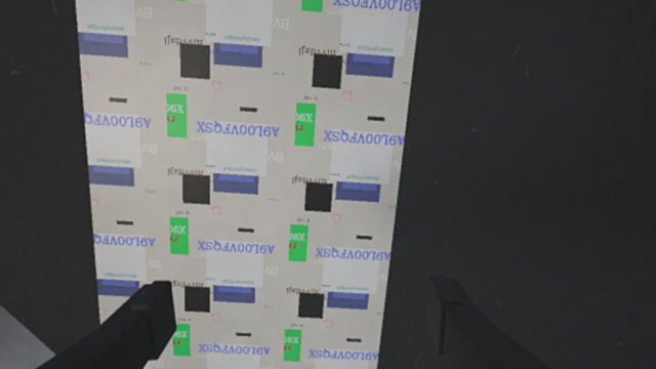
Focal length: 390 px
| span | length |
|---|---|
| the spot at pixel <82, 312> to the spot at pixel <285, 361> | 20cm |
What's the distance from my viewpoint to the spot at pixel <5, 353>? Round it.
Around 149cm

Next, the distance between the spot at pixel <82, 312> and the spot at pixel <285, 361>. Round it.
20cm

